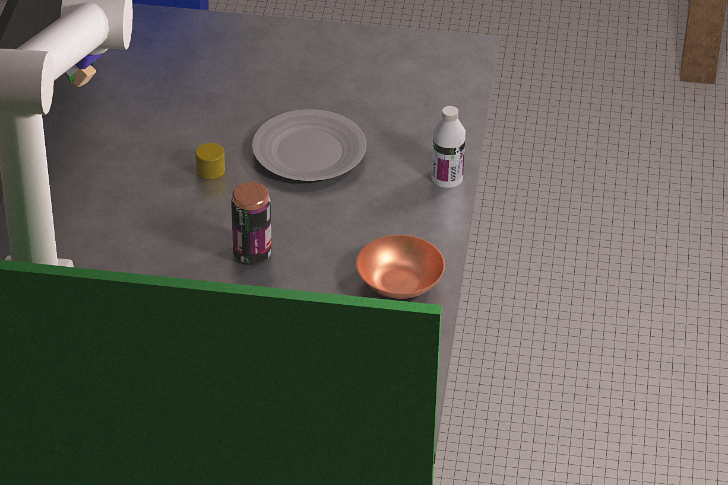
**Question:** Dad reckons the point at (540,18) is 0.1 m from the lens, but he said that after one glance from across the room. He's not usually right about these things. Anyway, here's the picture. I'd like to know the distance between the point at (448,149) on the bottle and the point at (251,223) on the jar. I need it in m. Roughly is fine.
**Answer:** 0.4 m

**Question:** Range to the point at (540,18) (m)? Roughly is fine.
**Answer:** 5.9 m

